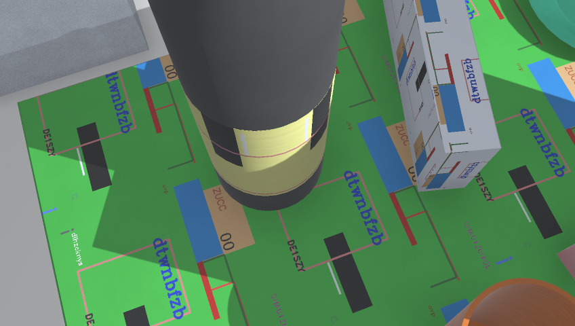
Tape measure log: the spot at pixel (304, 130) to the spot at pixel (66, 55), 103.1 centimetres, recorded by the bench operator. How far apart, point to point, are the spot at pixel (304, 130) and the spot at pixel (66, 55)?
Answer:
103.1 centimetres
